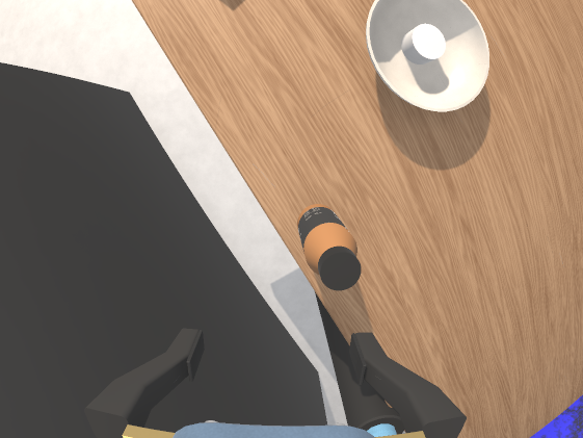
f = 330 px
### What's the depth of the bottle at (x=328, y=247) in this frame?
24.2 cm

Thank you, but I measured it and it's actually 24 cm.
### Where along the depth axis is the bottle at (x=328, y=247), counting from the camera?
24 cm

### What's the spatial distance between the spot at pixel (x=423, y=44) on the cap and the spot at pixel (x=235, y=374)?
66.6 cm

